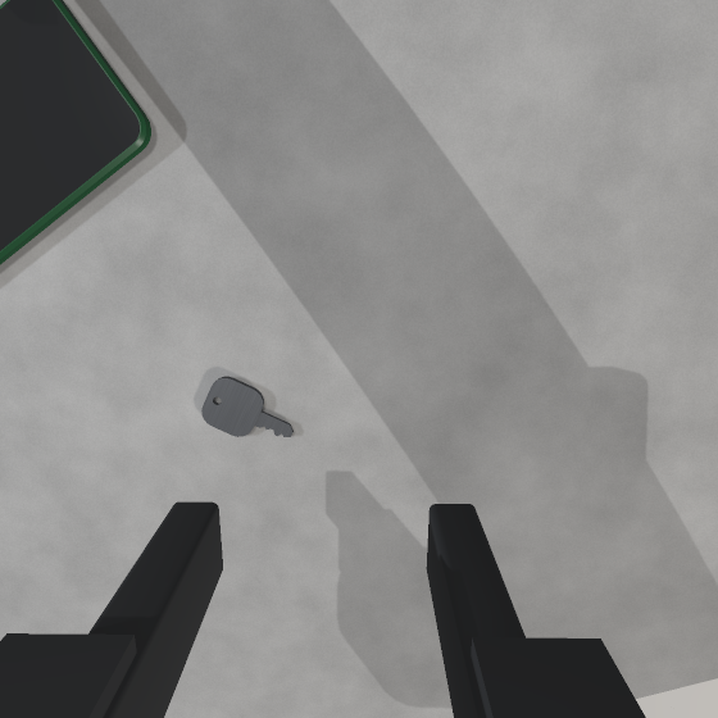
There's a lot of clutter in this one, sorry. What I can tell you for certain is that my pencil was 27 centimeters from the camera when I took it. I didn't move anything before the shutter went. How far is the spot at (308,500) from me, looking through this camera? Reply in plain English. The spot at (308,500) is at a depth of 25.6 centimeters.
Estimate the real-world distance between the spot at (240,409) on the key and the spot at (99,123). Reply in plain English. The spot at (240,409) on the key and the spot at (99,123) are 13.3 centimeters apart.
